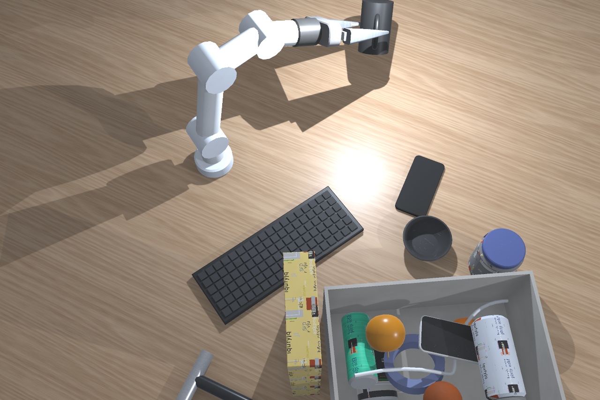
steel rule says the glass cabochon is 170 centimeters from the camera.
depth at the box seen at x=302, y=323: 93 centimeters
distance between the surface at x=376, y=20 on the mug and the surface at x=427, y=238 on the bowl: 47.9 centimeters
